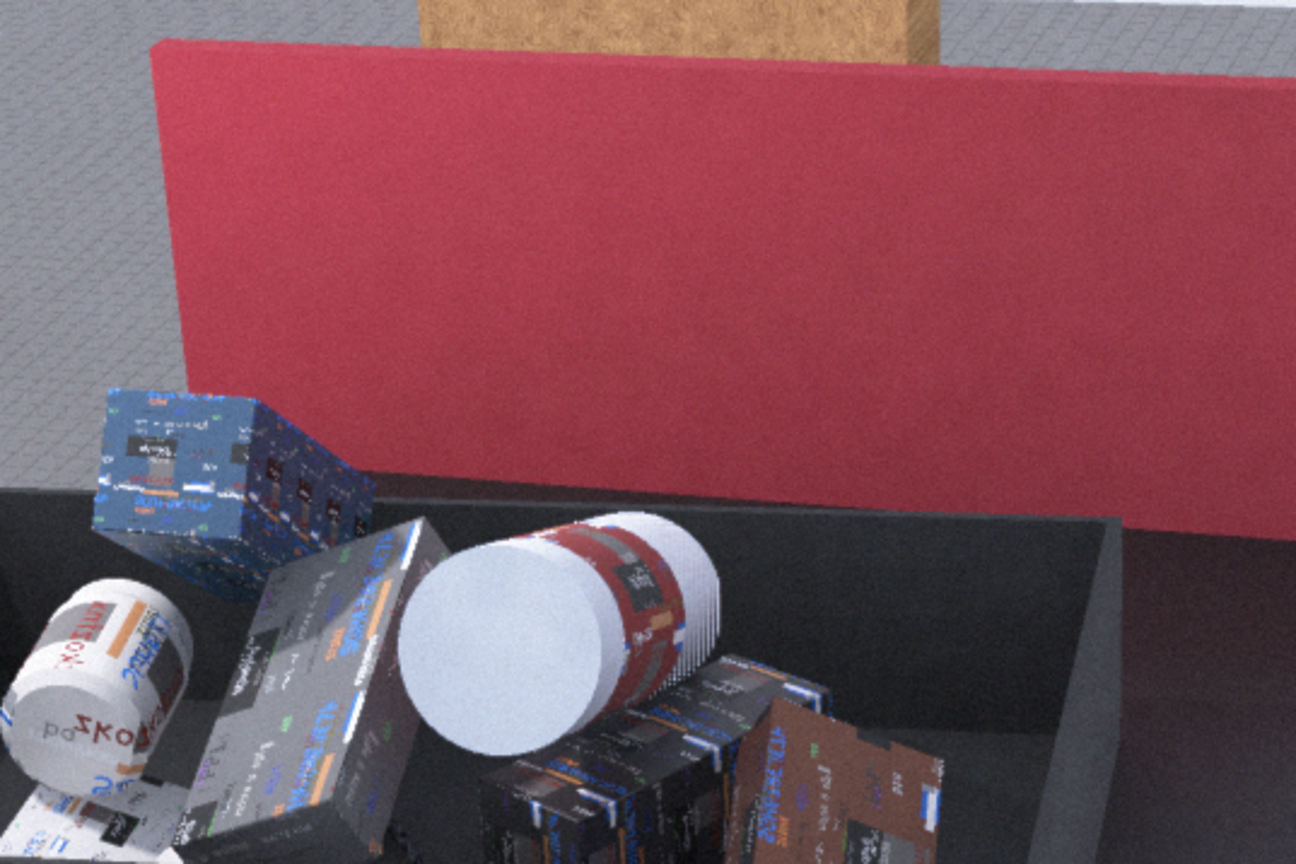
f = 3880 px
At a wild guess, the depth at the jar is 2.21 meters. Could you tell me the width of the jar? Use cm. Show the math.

Distance from the camera ~ 181.4 cm
Edges: (31, 652), (166, 723)
Span in pixels = sqrt((166 - 31)**2 + (723 - 652)**2) = 153 px
Actual span = distance from the camera * span in pixels / focal length = 181.4 * 153 / 3880 = 7.2 cm
